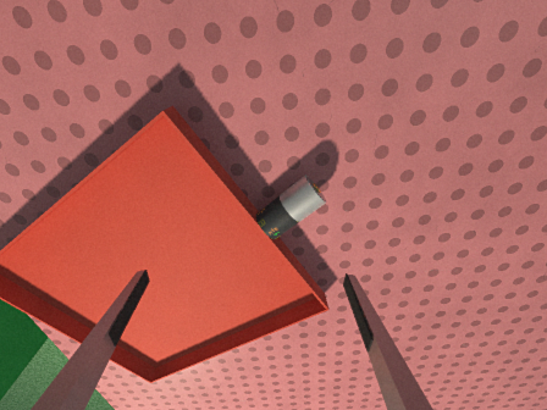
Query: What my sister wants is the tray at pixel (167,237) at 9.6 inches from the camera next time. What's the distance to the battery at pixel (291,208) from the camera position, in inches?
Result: 7.3 inches
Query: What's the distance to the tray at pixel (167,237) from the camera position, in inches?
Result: 8.6 inches
